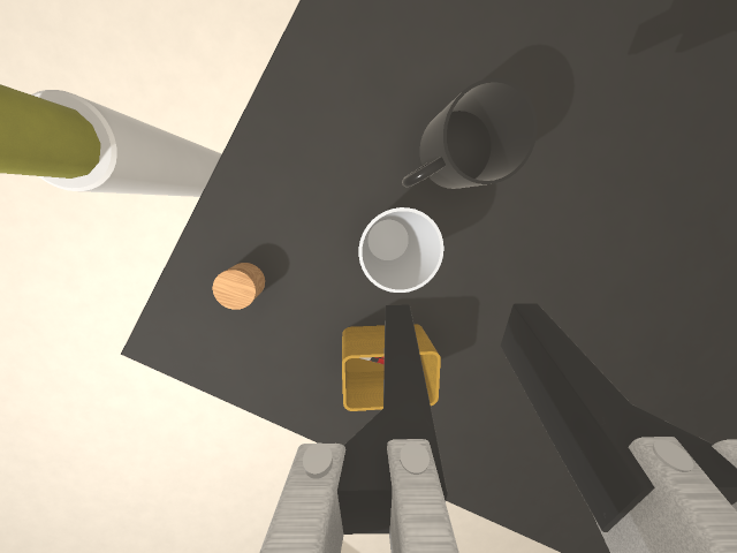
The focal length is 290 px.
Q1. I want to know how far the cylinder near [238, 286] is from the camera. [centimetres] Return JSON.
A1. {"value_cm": 30.1}

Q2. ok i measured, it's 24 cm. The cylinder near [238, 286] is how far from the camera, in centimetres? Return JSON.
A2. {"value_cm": 24}

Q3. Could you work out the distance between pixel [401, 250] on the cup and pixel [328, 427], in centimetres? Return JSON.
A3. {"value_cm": 21.1}

